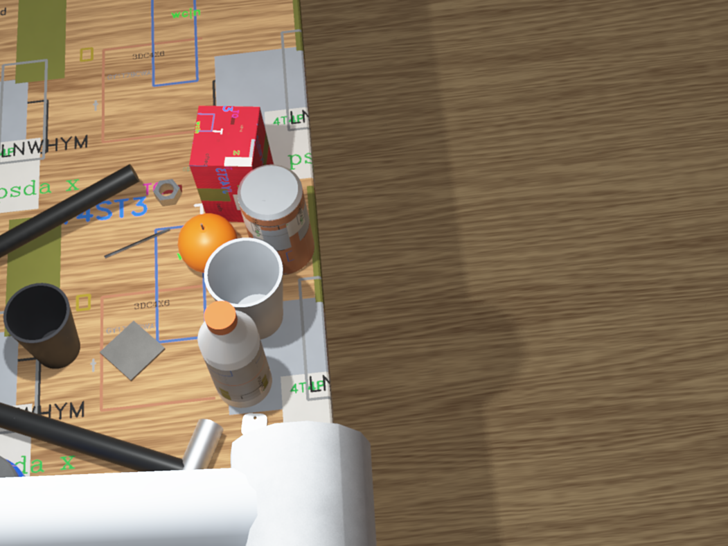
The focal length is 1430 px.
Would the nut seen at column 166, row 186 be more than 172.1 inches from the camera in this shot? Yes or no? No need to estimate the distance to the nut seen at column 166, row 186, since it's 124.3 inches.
No.
